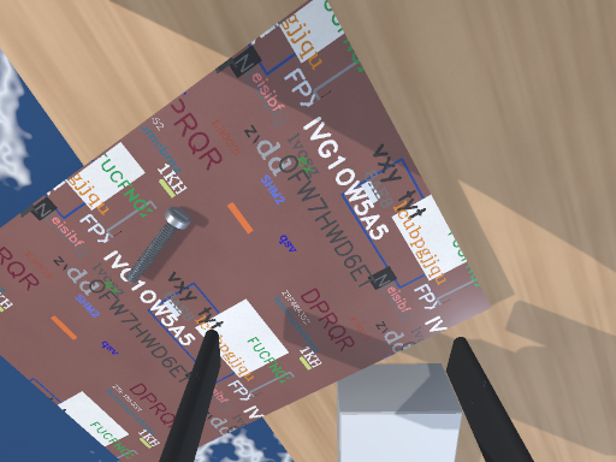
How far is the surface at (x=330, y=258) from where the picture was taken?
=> Maybe 15.4 cm.
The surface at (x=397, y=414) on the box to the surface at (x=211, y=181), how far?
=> Straight line: 13.3 cm.
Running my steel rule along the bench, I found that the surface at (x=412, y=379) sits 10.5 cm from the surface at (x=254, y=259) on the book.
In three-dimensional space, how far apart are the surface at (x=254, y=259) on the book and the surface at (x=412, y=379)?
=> Based on your figure, 10.5 cm.
